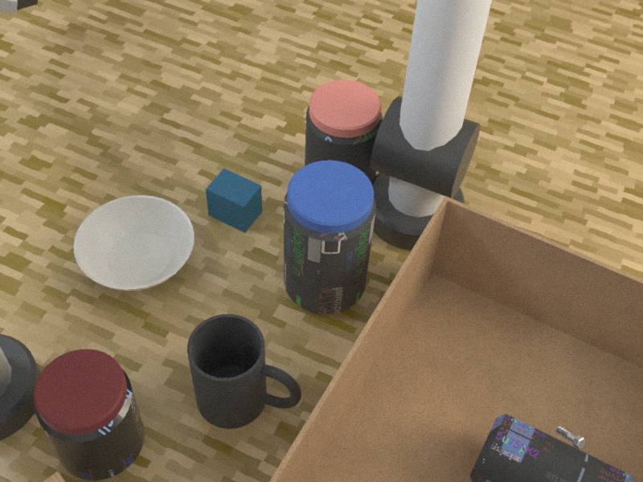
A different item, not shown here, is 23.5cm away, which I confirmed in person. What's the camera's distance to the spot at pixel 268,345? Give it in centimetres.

82.9cm

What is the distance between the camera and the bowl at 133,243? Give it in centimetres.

89.5cm

